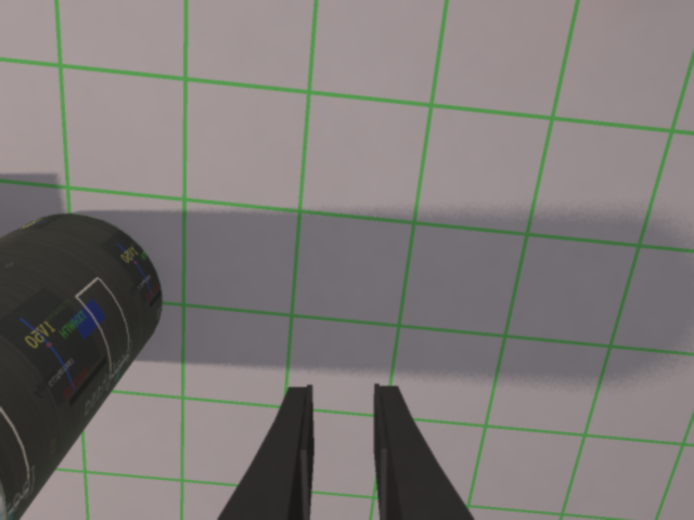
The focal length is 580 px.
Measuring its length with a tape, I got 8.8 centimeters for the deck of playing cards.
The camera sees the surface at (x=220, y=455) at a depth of 26.5 centimeters.
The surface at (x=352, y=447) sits 26.3 centimeters from the camera.
